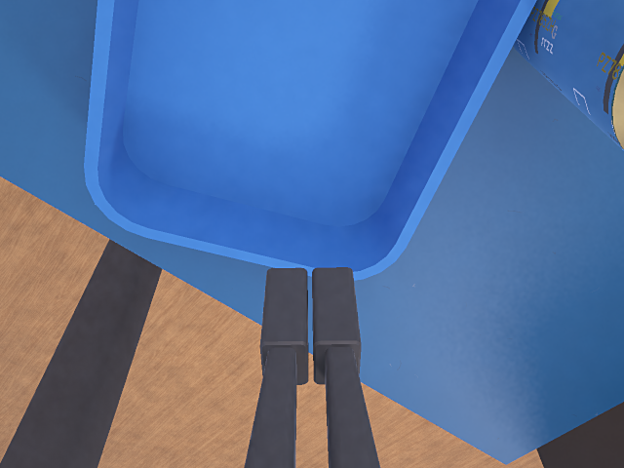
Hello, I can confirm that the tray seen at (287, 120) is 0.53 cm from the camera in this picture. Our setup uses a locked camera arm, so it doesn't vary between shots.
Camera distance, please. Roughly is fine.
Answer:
Roughly 30 cm. The 0.53 cm figure must have the wrong number or unit.
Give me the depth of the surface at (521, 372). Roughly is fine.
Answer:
about 43 cm
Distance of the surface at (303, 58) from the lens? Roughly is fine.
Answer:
about 28 cm
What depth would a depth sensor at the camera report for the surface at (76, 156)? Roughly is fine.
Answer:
about 31 cm
